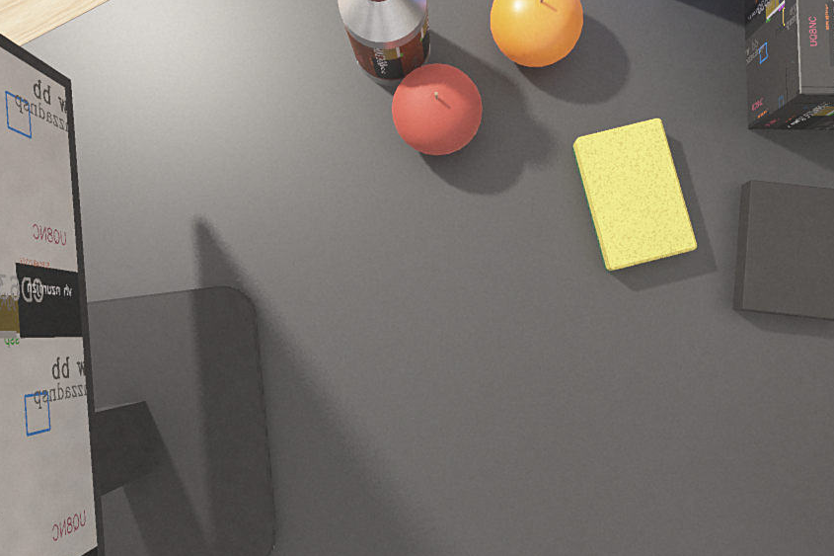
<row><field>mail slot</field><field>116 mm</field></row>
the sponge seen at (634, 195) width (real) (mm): 73
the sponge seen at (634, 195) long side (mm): 108
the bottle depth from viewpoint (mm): 535
